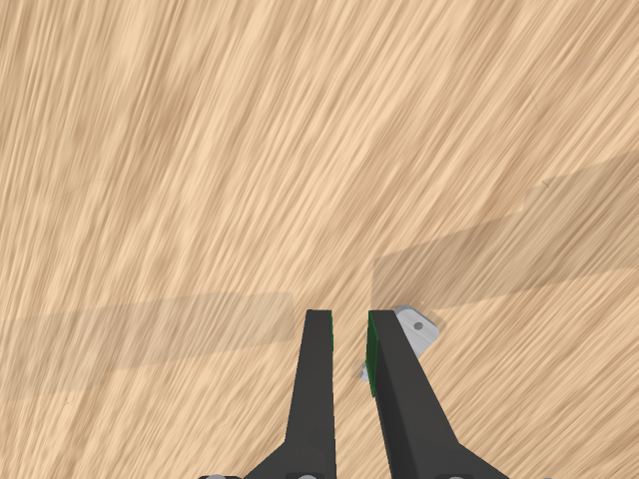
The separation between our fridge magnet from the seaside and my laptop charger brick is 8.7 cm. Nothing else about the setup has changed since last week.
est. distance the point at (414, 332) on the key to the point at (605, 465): 13.9 cm
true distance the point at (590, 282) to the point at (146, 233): 18.6 cm
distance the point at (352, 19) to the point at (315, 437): 11.9 cm
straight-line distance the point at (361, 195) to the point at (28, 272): 14.4 cm
